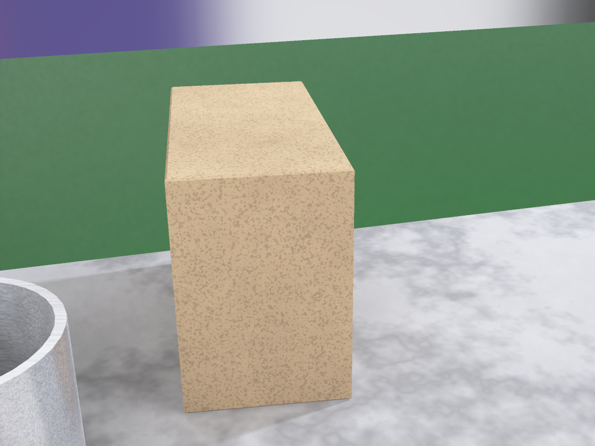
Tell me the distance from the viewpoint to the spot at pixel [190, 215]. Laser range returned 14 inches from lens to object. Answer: 14 inches
